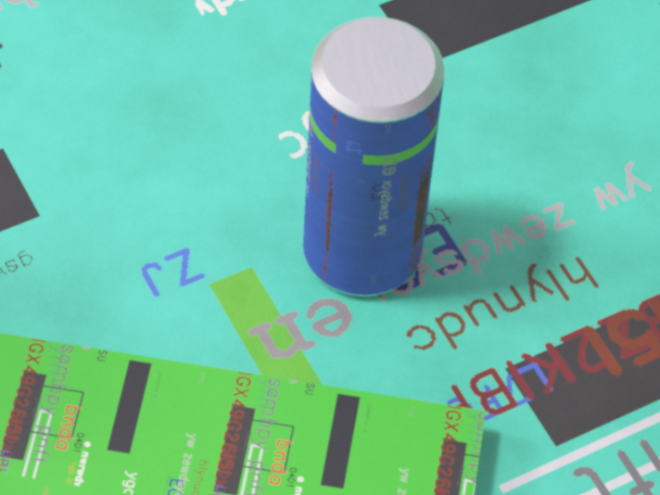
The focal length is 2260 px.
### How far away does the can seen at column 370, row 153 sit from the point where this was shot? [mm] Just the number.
905

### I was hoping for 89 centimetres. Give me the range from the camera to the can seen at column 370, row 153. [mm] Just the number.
905

